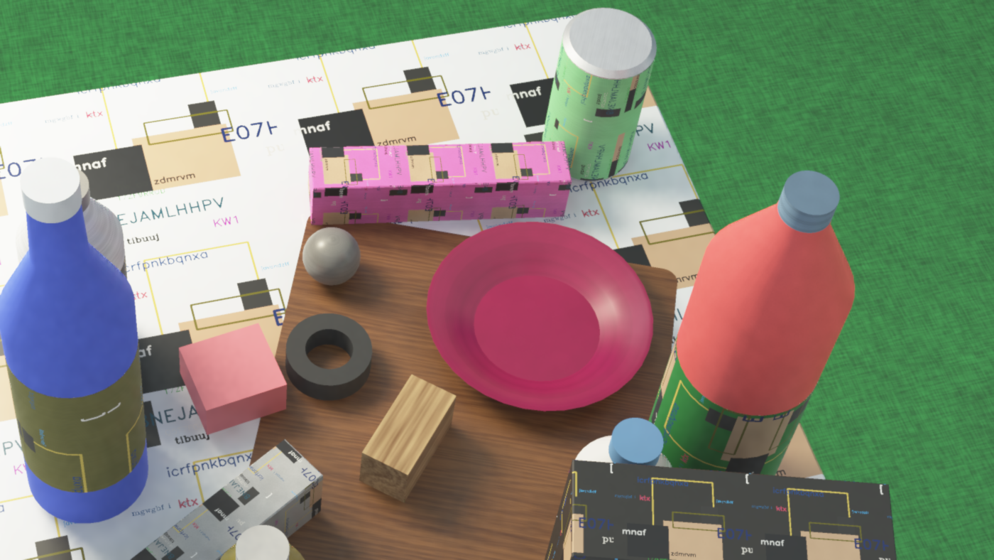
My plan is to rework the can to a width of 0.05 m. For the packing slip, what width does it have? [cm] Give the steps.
Distance ≈ 134.7 cm
Edges: (553, 83), (642, 105)
Size in pixels = sqrt((642 - 553)^2 + (105 - 83)^2) = 92 px
Focal length ≈ 1910 px
True size = distance * size in pixels / focal length = 134.7 * 92 / 1910 = 6.5 cm
